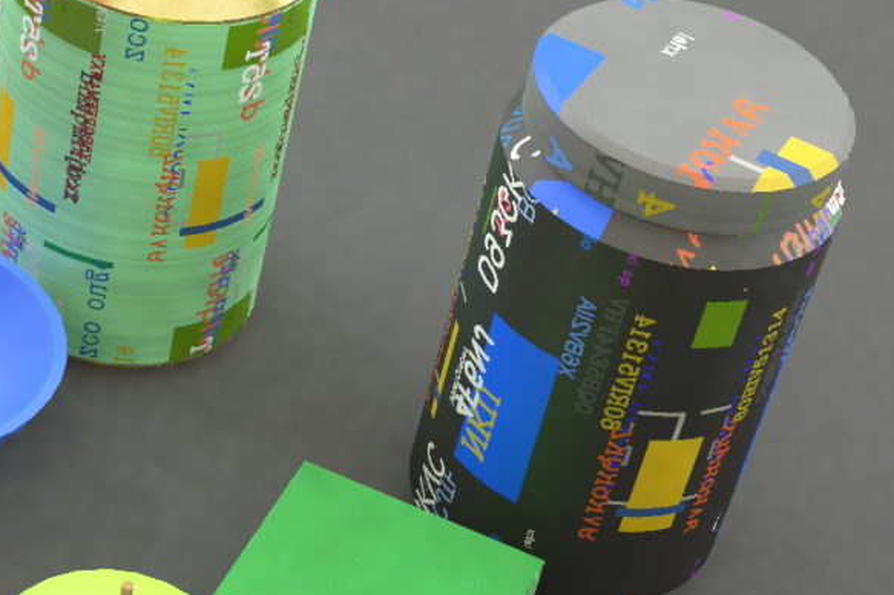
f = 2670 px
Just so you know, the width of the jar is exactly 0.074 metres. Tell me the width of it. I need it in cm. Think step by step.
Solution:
True size ≈ 7.4 cm (your figure)
No estimate is needed, so the answer is 7.4 cm.
